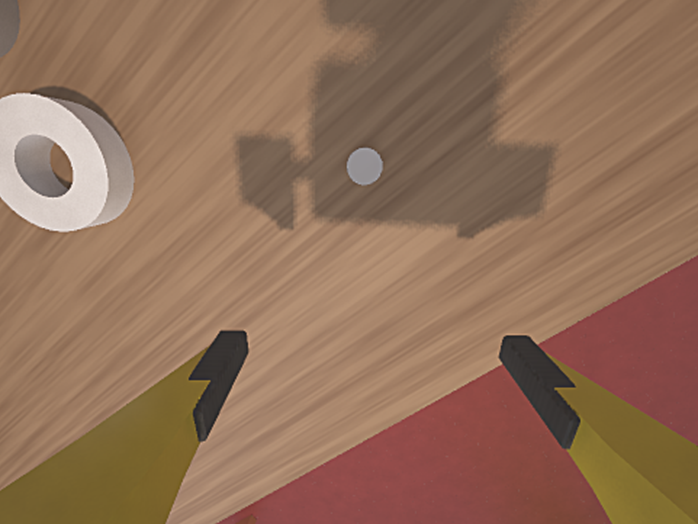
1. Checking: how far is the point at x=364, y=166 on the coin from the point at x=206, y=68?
They're about 9.6 cm apart.
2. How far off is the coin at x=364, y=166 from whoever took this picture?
That's 16.7 cm.
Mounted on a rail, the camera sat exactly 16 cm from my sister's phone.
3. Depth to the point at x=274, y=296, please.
Depth: 19.7 cm.
